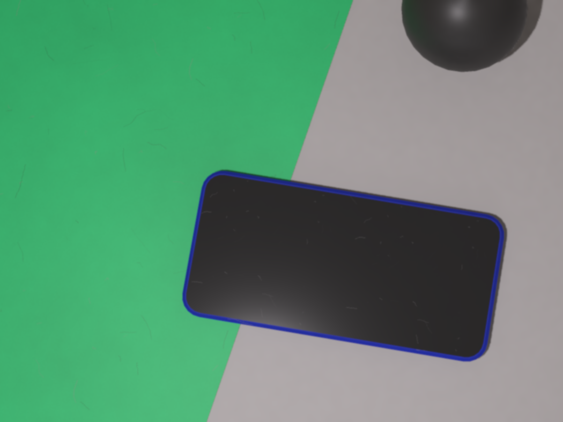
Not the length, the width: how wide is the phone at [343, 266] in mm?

68

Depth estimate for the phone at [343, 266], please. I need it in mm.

561

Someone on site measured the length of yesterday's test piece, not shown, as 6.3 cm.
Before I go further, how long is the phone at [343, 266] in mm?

141

